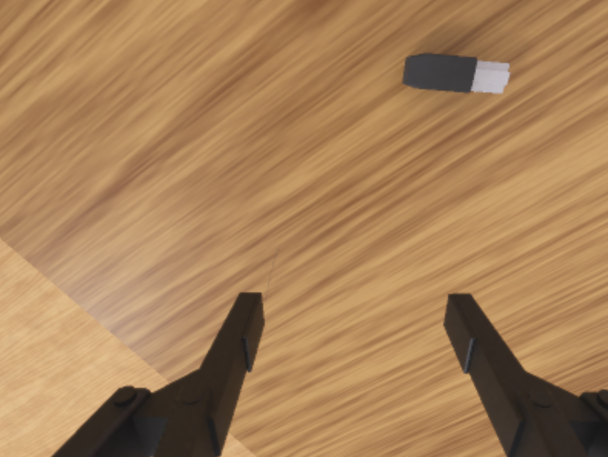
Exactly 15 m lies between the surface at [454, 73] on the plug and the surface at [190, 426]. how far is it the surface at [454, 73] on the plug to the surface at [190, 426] I think there's been a mix-up: it looks like 15.3 centimeters, not 15 m.
